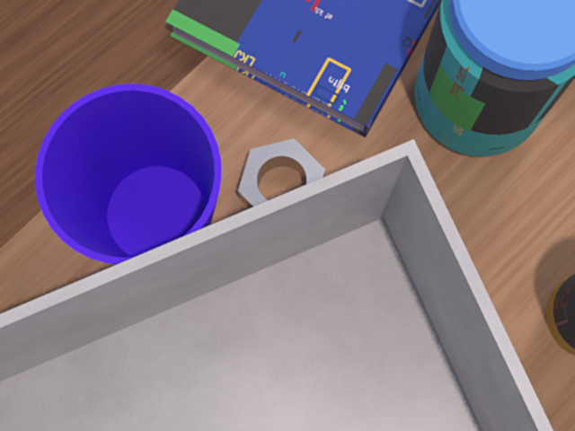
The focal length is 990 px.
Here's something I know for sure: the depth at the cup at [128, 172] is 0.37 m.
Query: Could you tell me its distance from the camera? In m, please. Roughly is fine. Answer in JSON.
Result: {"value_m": 0.37}
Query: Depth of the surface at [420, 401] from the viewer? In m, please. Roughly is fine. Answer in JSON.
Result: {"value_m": 0.35}
